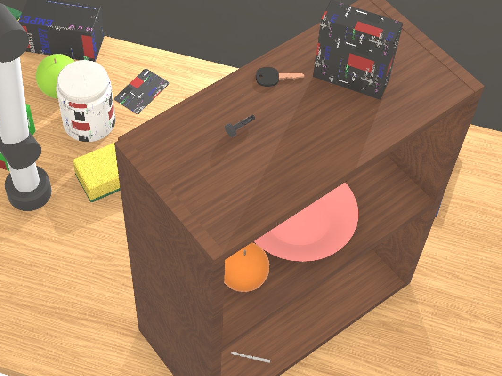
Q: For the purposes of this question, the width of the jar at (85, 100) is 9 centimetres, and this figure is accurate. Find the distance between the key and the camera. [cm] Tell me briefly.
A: Depth: 113.6 centimetres.
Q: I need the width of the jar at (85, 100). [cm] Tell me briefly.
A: 9 centimetres wide.
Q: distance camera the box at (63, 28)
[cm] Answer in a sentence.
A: The camera is 173.5 centimetres from the box at (63, 28).
